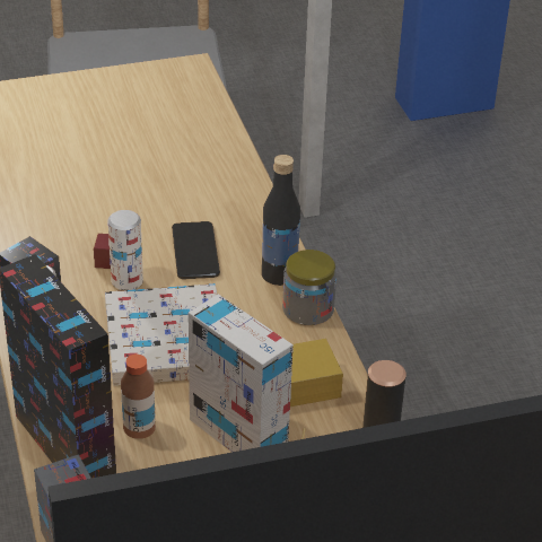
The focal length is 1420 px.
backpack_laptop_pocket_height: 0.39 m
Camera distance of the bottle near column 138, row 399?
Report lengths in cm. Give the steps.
Real size ≈ 4.5 cm
Opposite edges: (122, 397), (154, 396)
Size in the image = sqrt((154 - 122)^2 + (397 - 396)^2) = 32 px
Distance = focal length * real size / size in the image = 1420 * 4.5 / 32 = 199.7 cm
